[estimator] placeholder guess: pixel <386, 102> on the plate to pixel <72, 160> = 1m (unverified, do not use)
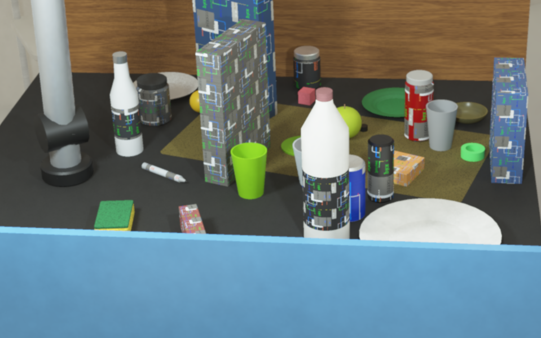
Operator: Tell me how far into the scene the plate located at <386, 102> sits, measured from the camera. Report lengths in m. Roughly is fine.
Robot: Roughly 2.8m
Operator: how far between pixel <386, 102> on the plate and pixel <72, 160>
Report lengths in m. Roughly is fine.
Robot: Roughly 0.8m
